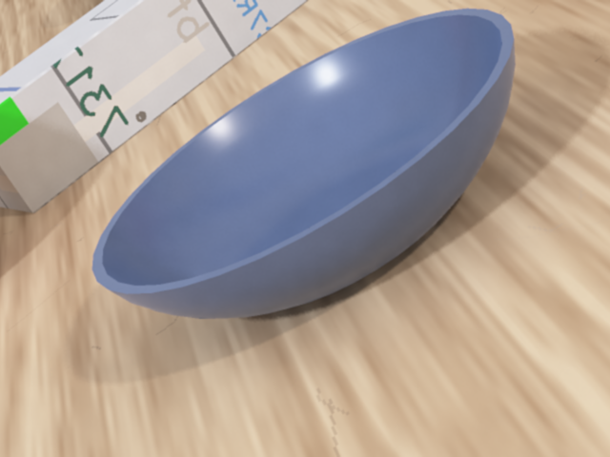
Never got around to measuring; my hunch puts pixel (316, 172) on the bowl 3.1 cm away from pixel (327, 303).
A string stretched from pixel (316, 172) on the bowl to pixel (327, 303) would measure 6.7 cm.
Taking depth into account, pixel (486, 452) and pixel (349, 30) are 29.5 cm apart.
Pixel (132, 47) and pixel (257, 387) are 26.1 cm apart.
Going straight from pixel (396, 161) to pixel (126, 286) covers 8.7 cm.
